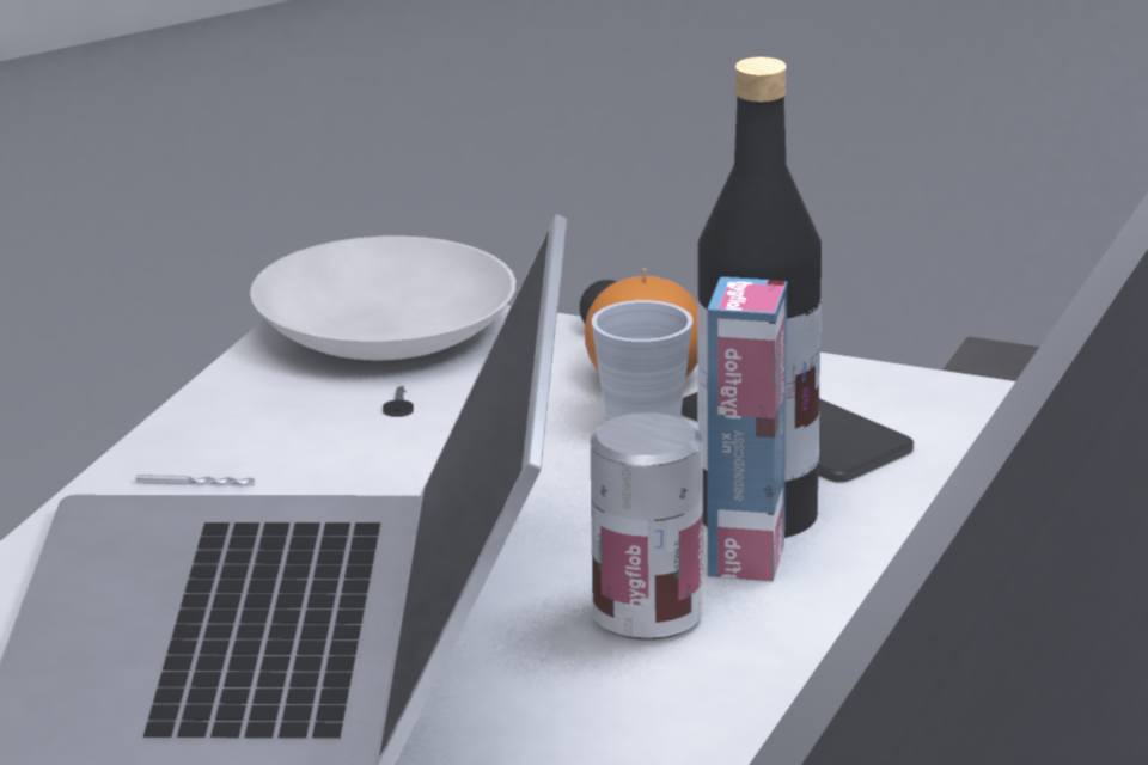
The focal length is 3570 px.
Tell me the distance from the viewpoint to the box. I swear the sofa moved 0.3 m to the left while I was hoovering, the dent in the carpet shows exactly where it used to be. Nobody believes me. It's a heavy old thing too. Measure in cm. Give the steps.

True span: about 4.7 cm
Endpoints: (708, 429), (785, 429)
Apparent span = 785 - 708 = 77 px
Distance from the camera = focal length * true span / apparent span = 3570 * 4.7 / 77 = 217.9 cm
